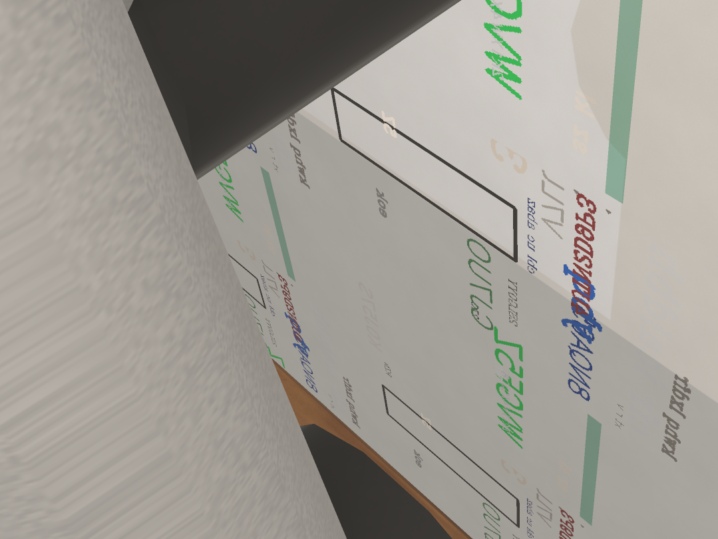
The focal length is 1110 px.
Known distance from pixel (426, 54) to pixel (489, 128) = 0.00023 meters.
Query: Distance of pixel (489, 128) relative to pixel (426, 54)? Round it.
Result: 0.00023 meters can't be right. It looks like about 0.05 meters.
